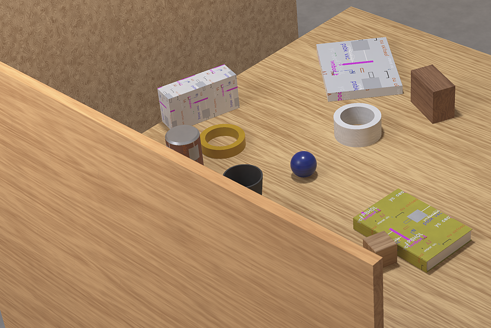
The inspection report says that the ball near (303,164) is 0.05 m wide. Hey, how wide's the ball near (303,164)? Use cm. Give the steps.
True size = 5.0 cm (given)
So the width is 5.0 cm.
